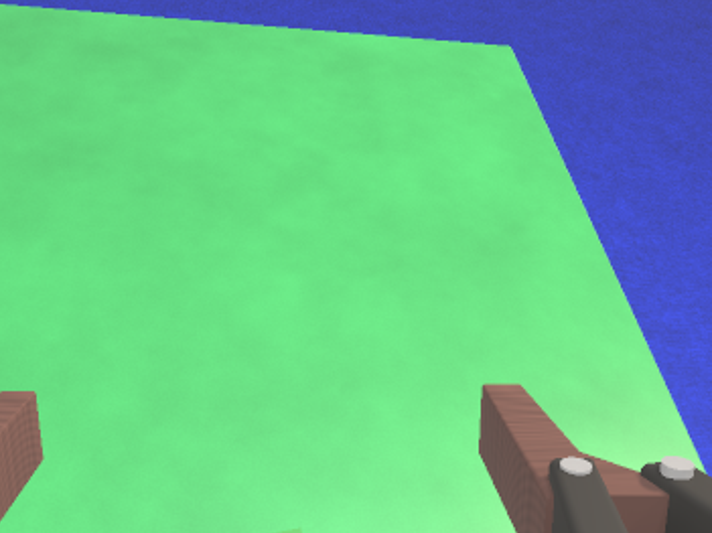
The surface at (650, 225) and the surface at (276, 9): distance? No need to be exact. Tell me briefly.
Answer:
About 118 cm.
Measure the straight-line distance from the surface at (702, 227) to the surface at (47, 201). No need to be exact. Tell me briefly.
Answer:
168 cm or so.
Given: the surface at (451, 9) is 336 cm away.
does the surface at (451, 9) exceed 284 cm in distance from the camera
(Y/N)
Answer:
Y
